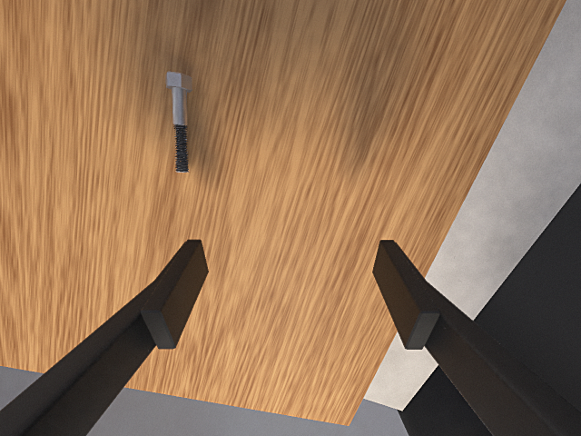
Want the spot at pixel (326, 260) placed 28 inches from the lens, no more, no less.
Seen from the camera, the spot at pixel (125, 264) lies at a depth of 6.6 inches.
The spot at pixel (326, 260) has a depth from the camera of 6.8 inches.
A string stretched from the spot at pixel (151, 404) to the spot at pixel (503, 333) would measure 70.6 inches.
